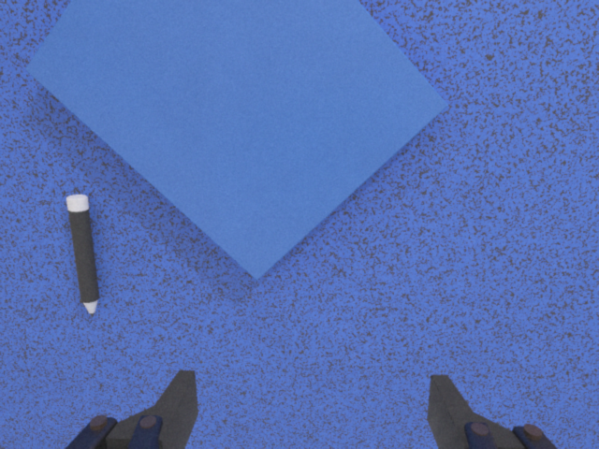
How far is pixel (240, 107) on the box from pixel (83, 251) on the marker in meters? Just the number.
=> 0.183
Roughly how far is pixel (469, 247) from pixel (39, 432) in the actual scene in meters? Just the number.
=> 0.472
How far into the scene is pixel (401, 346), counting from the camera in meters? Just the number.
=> 0.348
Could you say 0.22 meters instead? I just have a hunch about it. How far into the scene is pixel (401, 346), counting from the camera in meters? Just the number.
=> 0.348
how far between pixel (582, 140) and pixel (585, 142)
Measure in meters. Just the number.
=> 0.003
